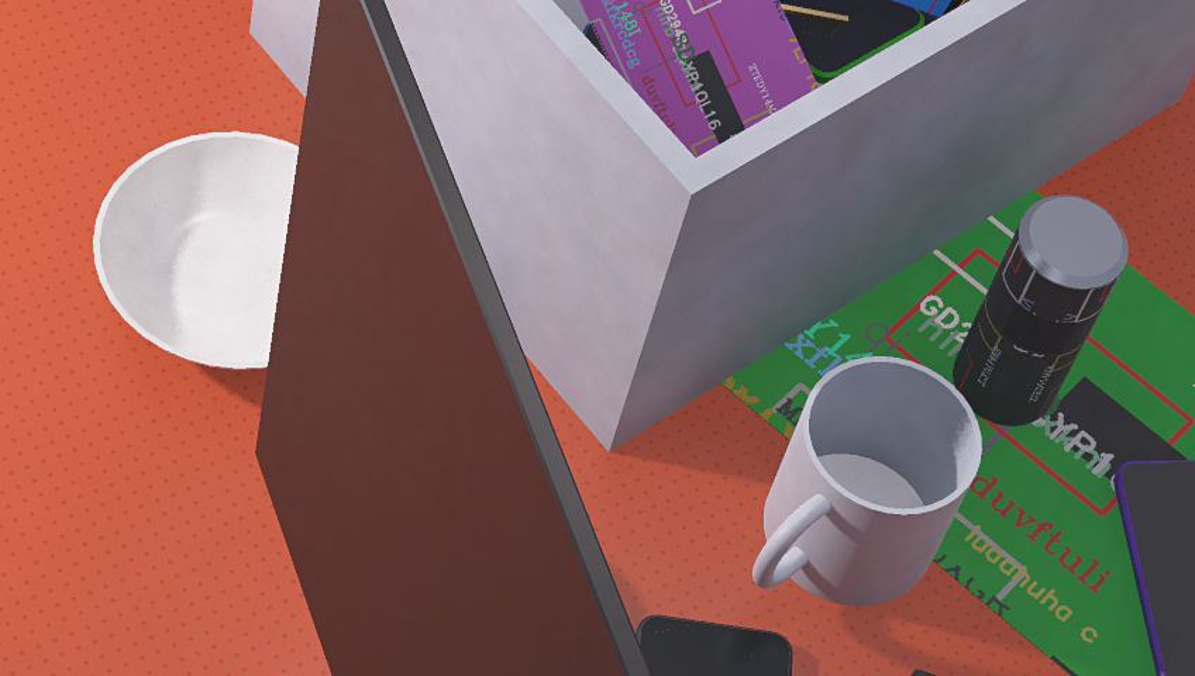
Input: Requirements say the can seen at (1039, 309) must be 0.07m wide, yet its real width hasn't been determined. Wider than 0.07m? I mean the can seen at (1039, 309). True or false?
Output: False.
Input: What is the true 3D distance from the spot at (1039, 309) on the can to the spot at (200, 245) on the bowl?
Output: About 0.41m.
